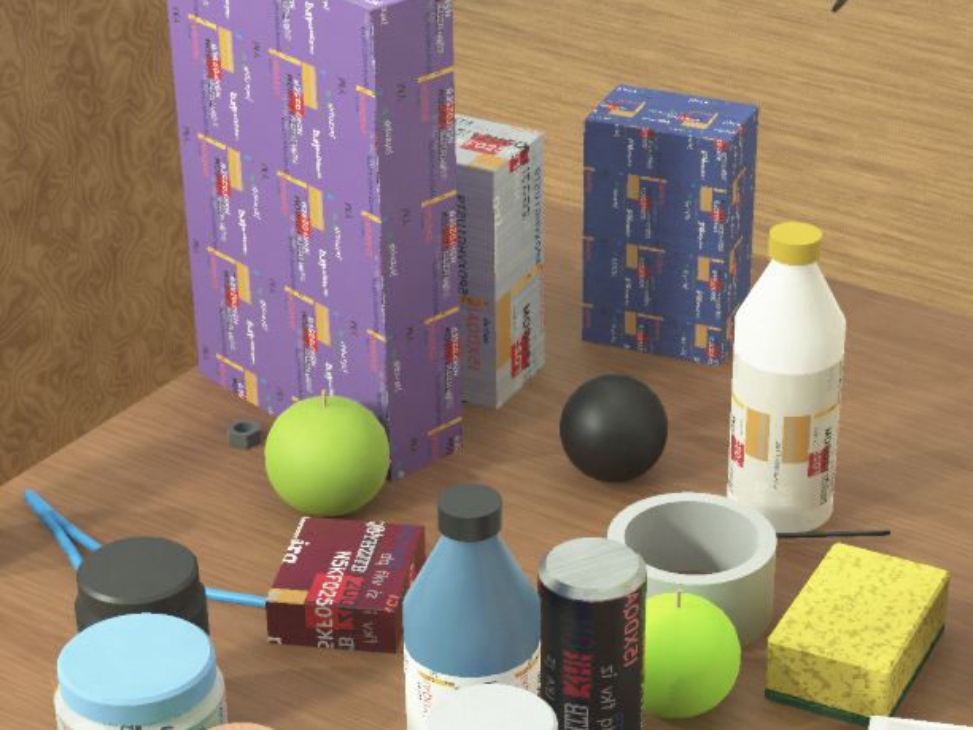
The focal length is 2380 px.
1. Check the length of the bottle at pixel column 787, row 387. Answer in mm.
188
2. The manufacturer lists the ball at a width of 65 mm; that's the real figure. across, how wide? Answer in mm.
65
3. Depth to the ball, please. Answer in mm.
1435
